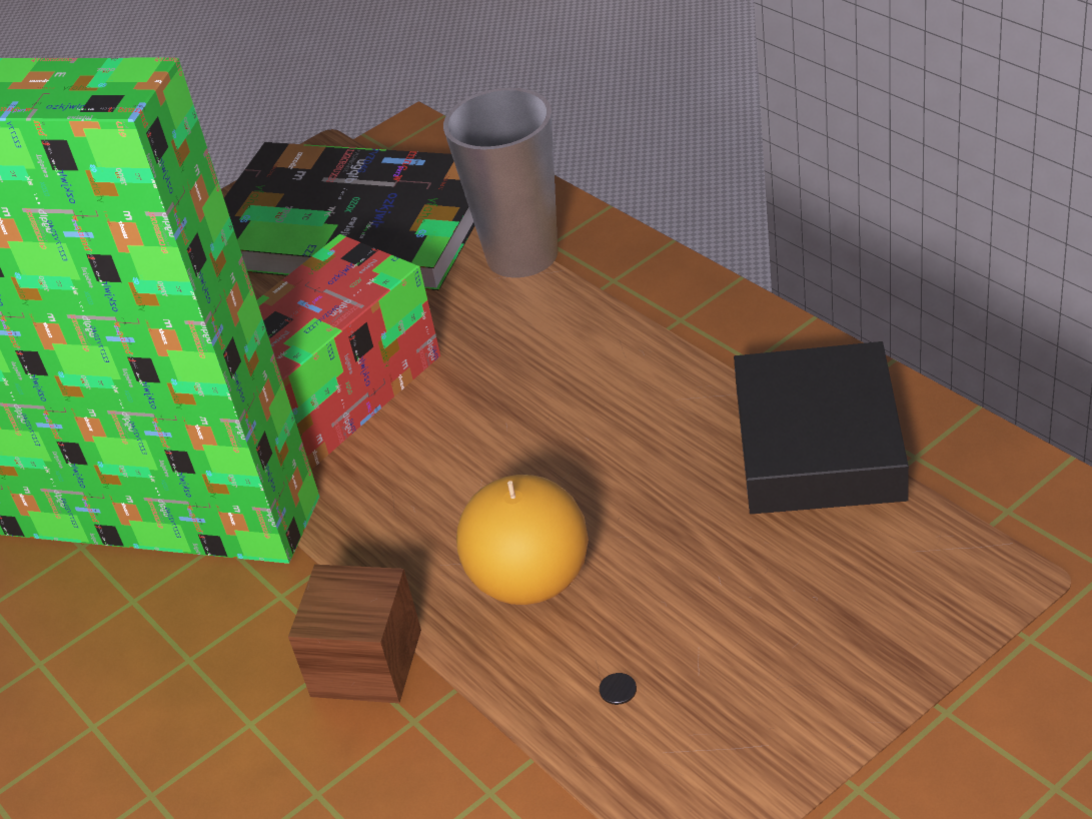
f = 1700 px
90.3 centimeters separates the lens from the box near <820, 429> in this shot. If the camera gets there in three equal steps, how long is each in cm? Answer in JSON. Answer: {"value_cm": 30.1}
